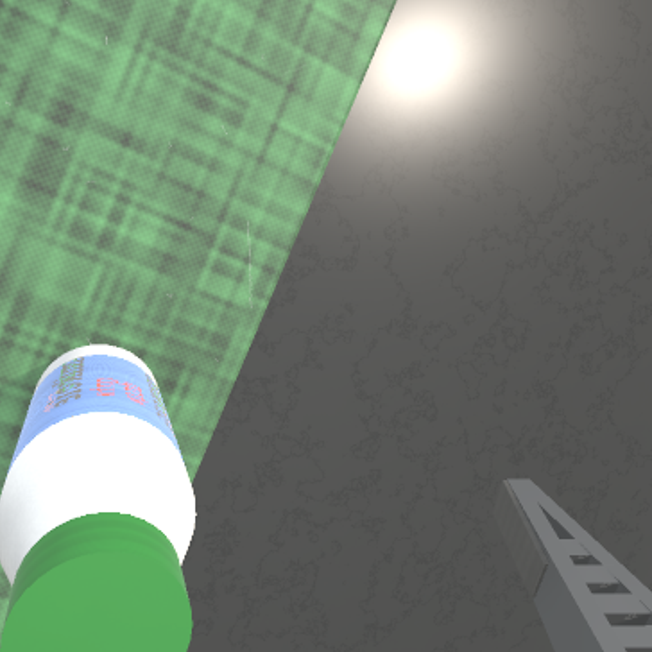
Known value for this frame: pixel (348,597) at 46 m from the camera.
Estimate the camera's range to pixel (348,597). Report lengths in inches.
Roughly 46.4 inches. The 46 m figure must have the wrong number or unit.
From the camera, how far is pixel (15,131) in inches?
7 inches
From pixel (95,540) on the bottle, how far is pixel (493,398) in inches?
46.4 inches
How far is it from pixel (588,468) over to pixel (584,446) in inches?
2 inches
